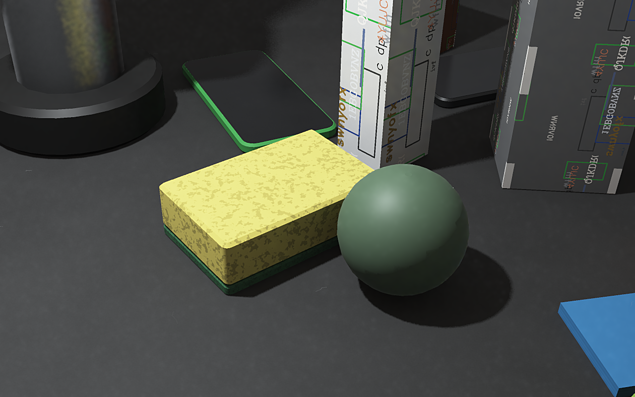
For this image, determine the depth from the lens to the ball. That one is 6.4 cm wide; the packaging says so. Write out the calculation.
True span = 6.4 cm (as stated)
Opposite edges: (342, 256), (462, 202)
Apparent span = sqrt((462 - 342)^2 + (256 - 202)^2) = 132 px
Focal length ≈ 760 px
Depth = focal length * true span / apparent span = 760 * 6.4 / 132 = 36.8 cm
